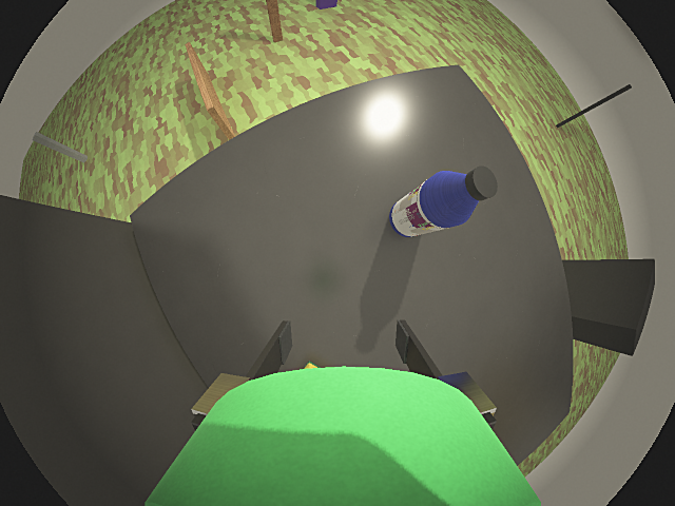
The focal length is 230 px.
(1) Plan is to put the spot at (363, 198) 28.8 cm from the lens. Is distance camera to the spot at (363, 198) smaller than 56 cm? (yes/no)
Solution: yes
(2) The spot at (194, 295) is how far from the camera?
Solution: approximately 34.3 cm
